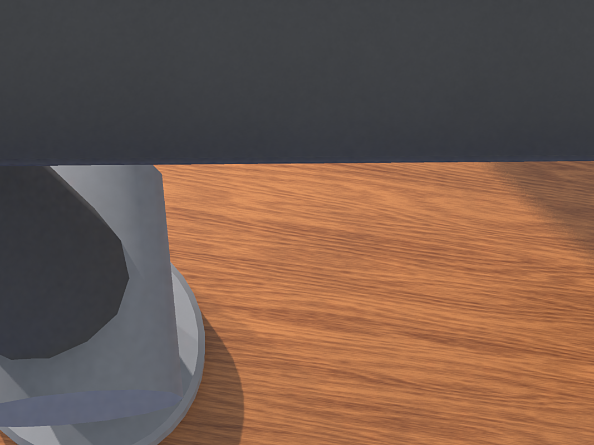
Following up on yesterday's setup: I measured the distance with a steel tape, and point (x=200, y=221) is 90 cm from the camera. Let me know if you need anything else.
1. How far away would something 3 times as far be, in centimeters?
That comes to 270 cm.
